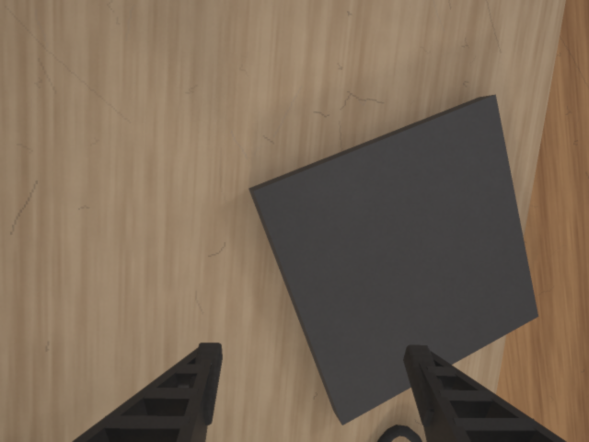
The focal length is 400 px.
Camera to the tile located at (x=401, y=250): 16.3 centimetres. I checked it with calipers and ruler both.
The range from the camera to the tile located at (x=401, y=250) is 16.3 centimetres.
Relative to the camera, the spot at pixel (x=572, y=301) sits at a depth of 21.3 centimetres.
